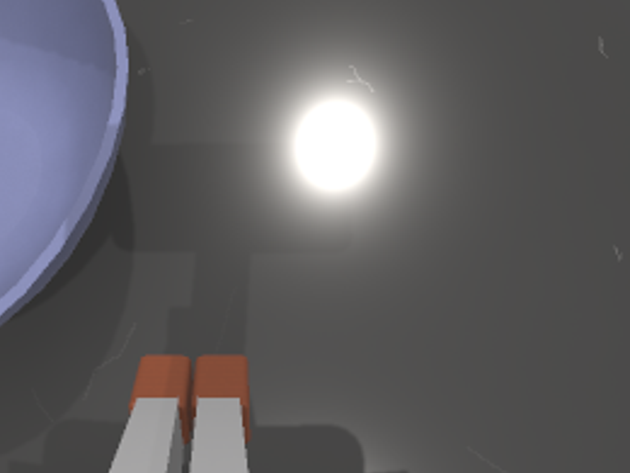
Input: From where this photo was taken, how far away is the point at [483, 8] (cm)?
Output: 19.2
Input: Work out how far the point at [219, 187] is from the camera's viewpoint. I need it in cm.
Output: 16
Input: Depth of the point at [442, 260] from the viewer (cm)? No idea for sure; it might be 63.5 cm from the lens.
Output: 15.9
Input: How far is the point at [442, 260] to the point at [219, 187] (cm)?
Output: 7.4
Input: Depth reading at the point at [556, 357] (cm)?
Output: 15.2
